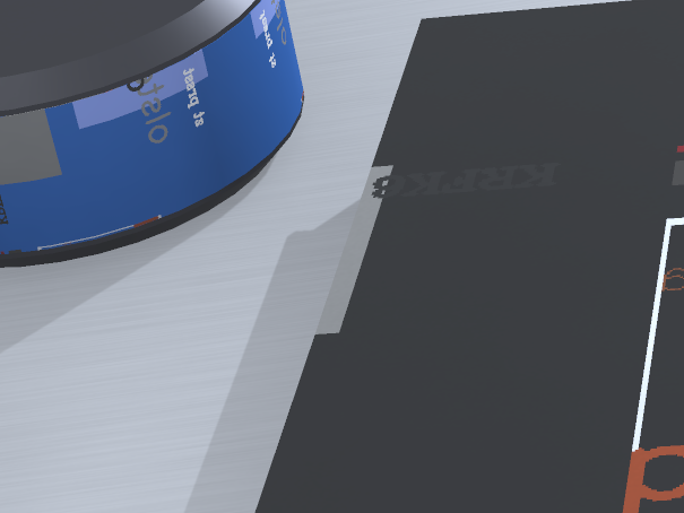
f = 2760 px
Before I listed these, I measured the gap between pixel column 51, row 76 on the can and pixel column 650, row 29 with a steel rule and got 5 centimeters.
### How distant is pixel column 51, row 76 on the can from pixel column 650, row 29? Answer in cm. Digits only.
5

